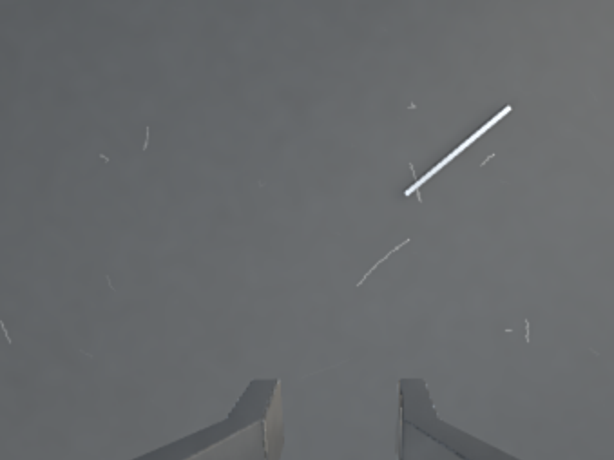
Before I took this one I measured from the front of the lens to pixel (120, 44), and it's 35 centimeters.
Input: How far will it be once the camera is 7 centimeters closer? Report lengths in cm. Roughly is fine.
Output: 28 centimeters
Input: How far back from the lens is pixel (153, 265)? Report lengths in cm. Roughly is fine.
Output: 39 centimeters
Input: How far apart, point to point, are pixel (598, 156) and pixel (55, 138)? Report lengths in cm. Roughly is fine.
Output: 35 centimeters
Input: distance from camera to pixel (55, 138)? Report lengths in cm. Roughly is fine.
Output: 37 centimeters
